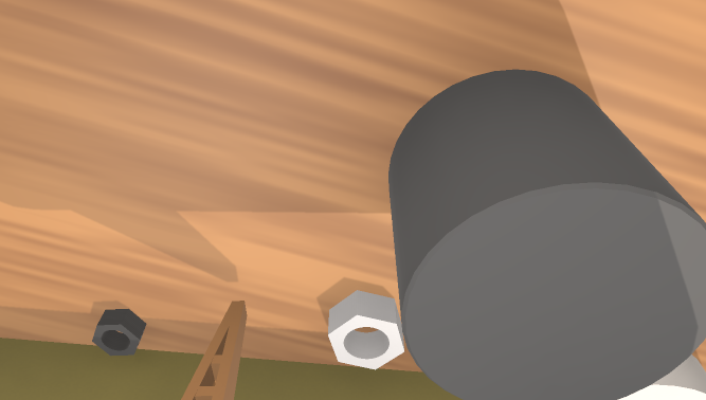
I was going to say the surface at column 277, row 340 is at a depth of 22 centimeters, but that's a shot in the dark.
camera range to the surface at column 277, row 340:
17 centimeters
